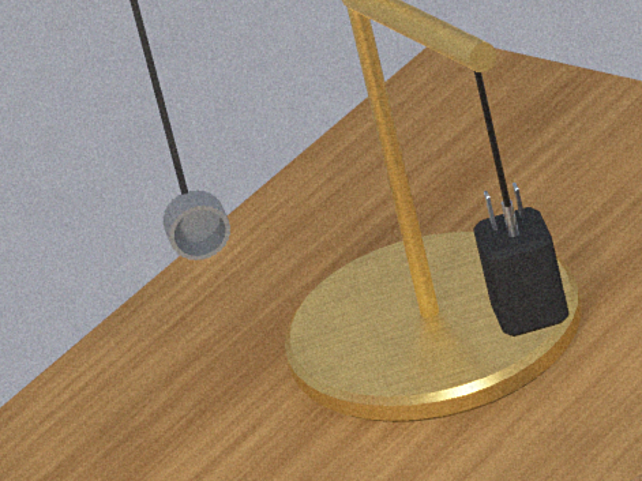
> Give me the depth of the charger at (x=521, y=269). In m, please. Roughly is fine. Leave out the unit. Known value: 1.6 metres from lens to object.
1.6
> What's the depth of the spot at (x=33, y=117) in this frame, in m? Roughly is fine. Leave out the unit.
2.8
